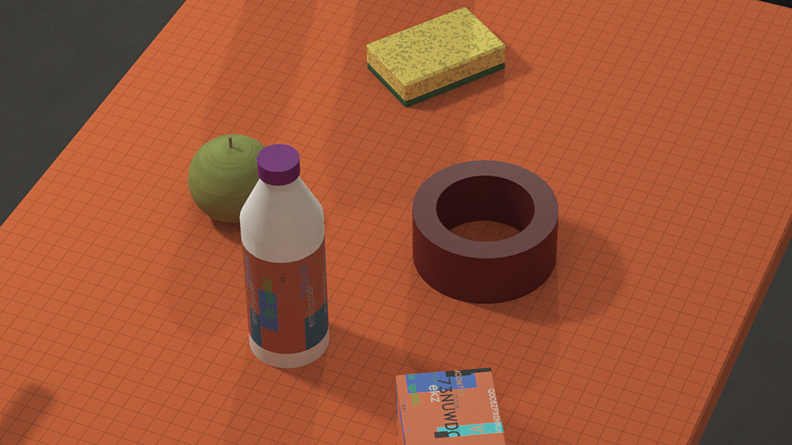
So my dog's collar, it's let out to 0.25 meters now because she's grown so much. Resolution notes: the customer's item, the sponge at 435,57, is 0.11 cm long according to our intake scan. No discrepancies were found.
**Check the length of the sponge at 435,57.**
Roughly 0.11 meters. The 0.11 cm figure must have the wrong number or unit.

